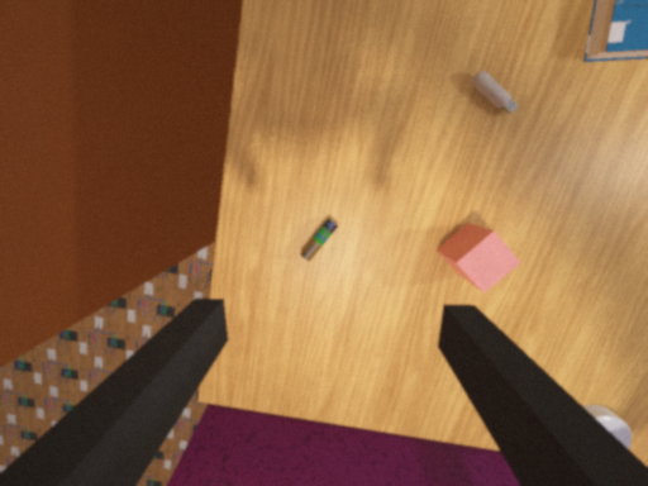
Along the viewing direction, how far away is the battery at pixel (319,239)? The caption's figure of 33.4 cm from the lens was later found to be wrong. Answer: 27 cm.
